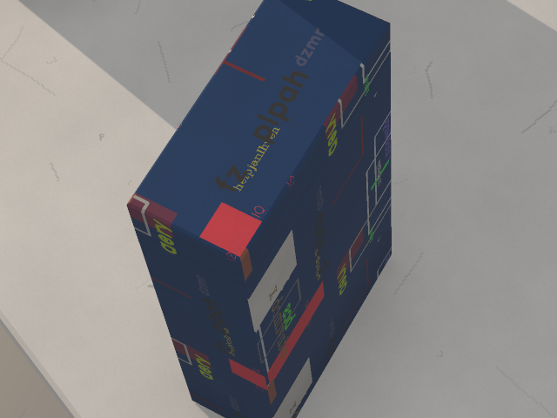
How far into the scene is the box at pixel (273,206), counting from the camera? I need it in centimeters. 45.1
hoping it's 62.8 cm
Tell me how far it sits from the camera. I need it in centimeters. 45.1
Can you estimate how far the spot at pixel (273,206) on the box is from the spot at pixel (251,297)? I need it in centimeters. 3.3
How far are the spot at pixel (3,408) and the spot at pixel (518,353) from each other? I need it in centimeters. 106.2
